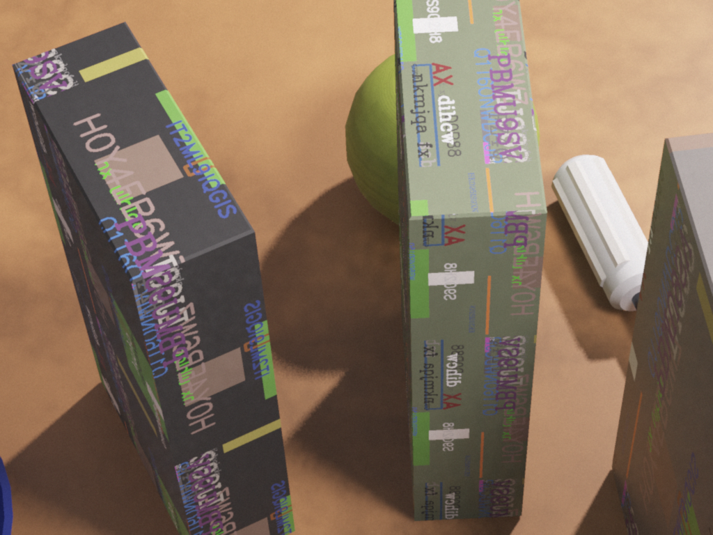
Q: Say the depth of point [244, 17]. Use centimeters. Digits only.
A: 79.3
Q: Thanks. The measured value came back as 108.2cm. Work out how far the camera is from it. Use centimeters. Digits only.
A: 108.2
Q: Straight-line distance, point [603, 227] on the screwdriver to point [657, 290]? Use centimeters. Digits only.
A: 21.1
